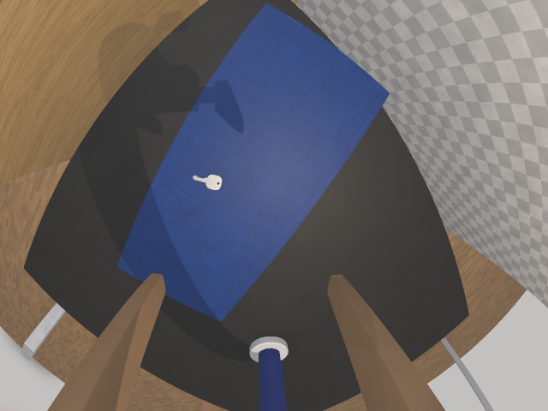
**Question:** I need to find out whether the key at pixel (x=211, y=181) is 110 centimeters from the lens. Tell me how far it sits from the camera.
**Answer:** The distance between the lens and the key at pixel (x=211, y=181) is 36.5 centimeters.

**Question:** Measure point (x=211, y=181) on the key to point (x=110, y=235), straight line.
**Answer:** Straight-line distance, point (x=211, y=181) on the key to point (x=110, y=235): 22.9 centimeters.

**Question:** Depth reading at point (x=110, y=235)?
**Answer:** The camera sees point (x=110, y=235) at a depth of 38 centimeters.

